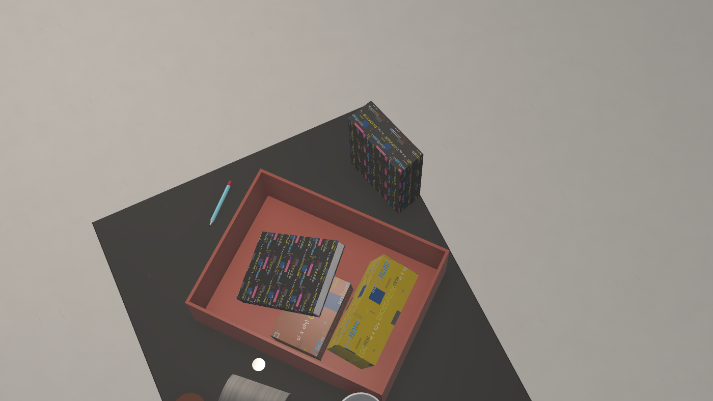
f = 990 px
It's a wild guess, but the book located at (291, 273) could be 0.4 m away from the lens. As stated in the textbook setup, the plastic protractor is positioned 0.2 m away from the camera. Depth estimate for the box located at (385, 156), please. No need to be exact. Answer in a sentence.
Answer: The depth of the box located at (385, 156) is 1.8 m.
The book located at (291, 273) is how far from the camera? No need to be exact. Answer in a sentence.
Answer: Along the camera's viewing axis, the book located at (291, 273) is 1.8 m out.
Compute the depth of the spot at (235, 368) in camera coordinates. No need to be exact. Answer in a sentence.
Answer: The spot at (235, 368) is at a depth of 1.9 m.
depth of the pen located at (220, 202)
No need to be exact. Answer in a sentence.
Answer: In camera coordinates, the pen located at (220, 202) has a depth of 2 m.
